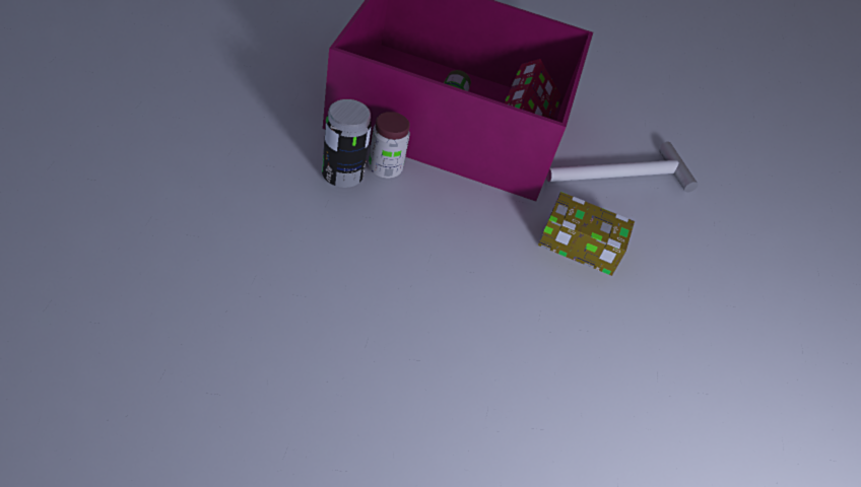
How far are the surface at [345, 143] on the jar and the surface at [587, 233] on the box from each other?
0.405 m

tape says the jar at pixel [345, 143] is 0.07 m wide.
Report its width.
0.07 m

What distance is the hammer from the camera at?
1.364 m

